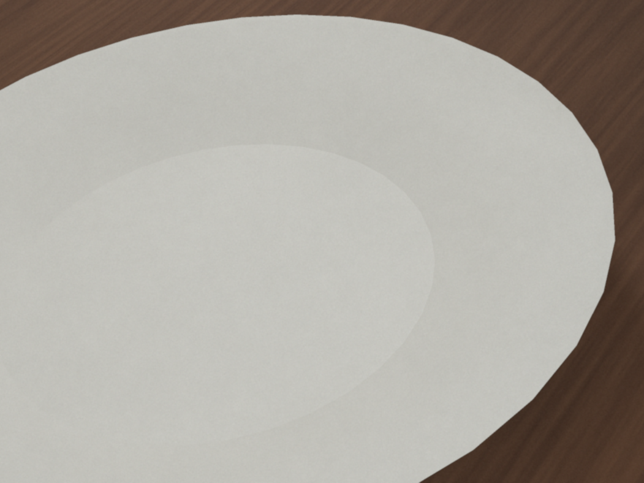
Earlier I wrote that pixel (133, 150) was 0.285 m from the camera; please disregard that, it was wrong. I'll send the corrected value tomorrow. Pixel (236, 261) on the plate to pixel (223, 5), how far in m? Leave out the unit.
0.133
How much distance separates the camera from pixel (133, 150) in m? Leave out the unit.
0.33
